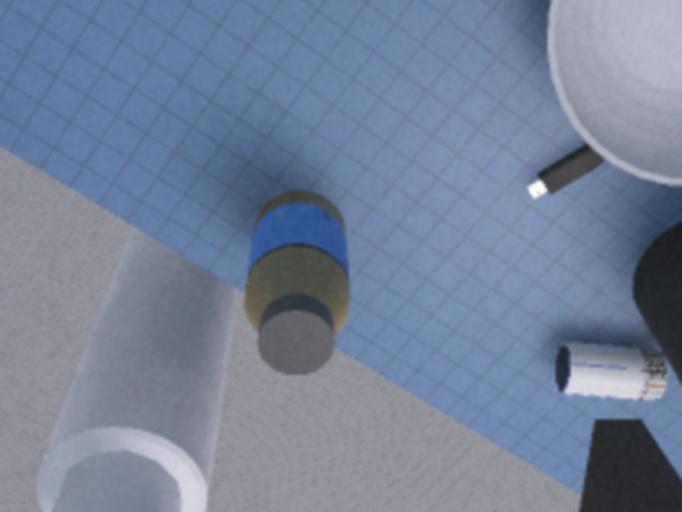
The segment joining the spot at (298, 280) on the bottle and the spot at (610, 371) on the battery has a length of 18 cm.
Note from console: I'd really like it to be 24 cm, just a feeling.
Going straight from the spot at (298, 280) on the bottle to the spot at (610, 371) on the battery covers 18 cm.
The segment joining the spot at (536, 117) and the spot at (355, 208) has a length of 9 cm.
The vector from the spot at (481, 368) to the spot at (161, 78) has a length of 22 cm.
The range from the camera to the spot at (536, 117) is 43 cm.
